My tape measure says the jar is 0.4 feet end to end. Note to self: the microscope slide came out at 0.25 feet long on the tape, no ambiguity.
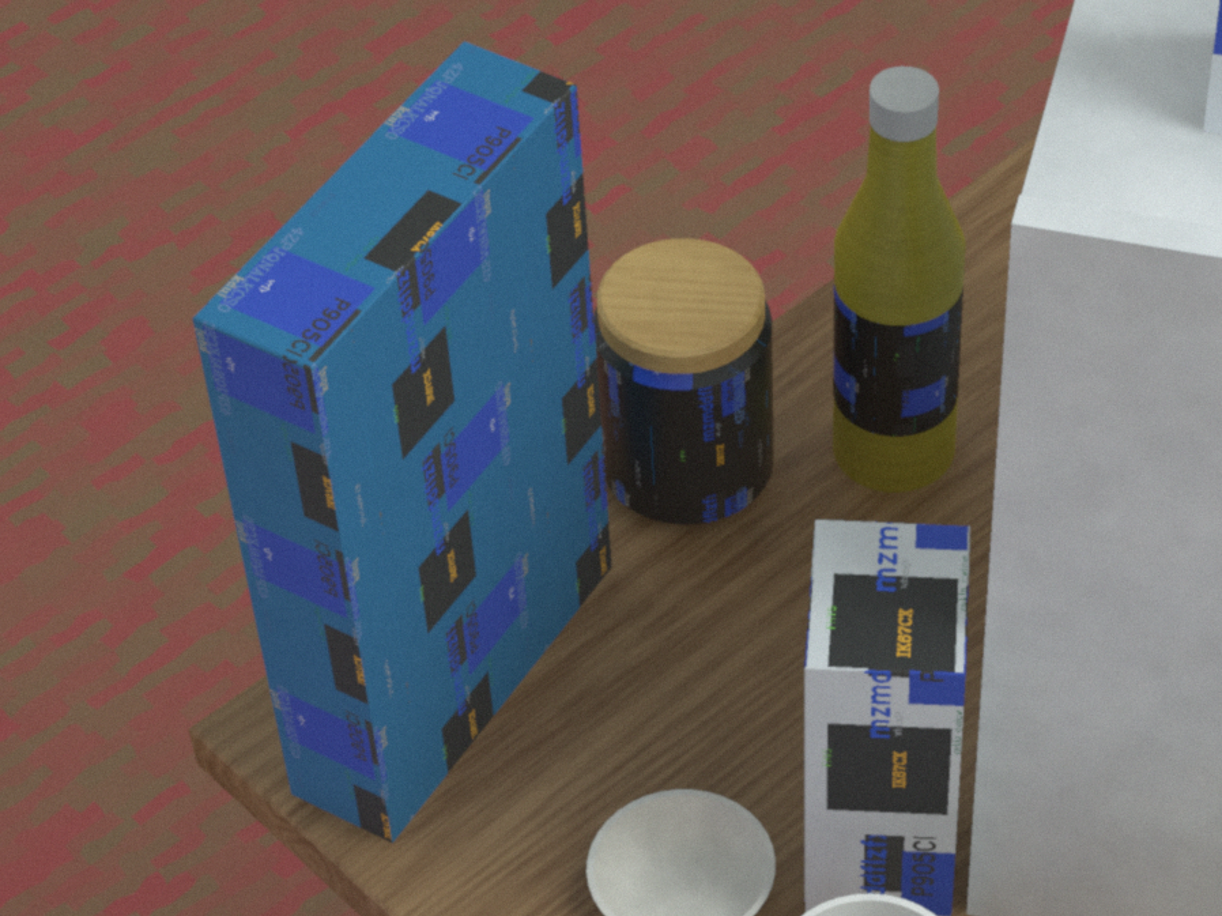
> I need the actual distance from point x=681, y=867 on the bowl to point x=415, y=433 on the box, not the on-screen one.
0.7 feet.
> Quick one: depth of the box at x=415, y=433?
3.7 feet.
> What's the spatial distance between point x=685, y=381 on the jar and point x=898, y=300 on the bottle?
0.3 feet.
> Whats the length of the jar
0.4 feet.
